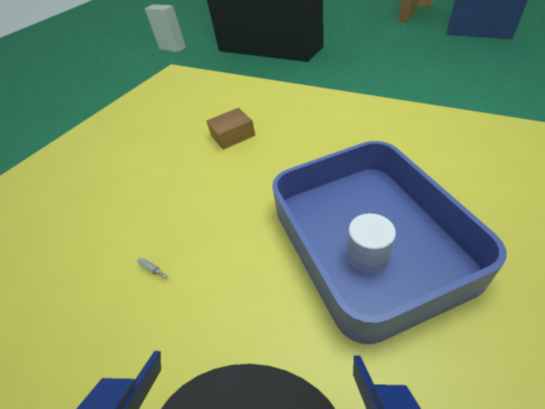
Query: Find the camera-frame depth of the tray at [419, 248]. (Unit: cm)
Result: About 27.8 centimetres from the camera.
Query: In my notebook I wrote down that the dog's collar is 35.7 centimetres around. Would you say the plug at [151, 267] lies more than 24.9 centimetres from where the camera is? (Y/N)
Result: Y.
